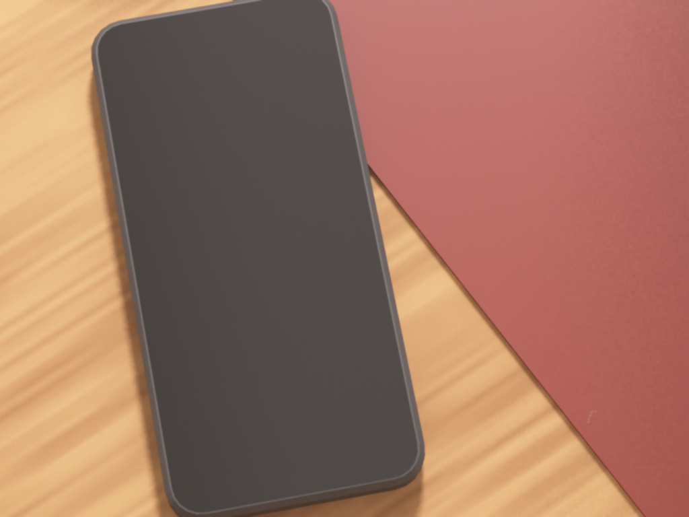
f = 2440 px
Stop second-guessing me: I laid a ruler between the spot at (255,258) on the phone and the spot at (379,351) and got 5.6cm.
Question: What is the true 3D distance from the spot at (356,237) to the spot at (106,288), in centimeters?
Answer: 9.2

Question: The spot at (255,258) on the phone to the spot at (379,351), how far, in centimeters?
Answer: 5.6

